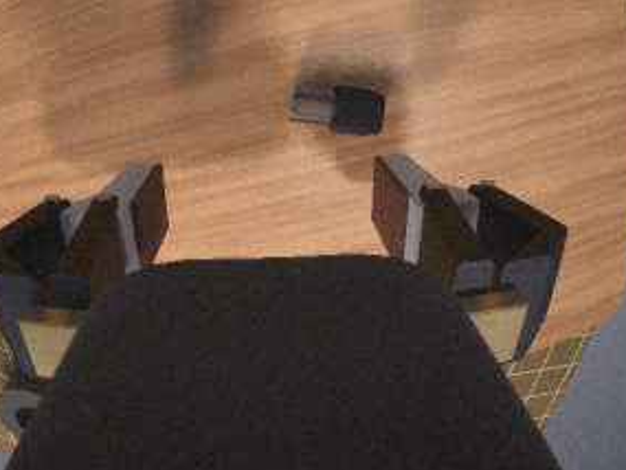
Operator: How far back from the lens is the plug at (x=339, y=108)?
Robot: approx. 0.152 m
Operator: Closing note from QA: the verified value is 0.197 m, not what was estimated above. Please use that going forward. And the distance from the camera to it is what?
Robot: 0.197 m
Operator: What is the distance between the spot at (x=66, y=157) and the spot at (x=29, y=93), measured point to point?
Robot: approx. 0.039 m
